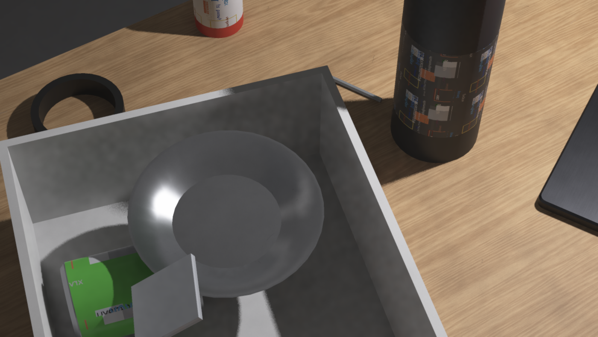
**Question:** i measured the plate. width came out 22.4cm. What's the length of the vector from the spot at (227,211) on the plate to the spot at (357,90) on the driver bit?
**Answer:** around 34.4cm

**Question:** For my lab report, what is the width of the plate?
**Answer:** 22.4cm

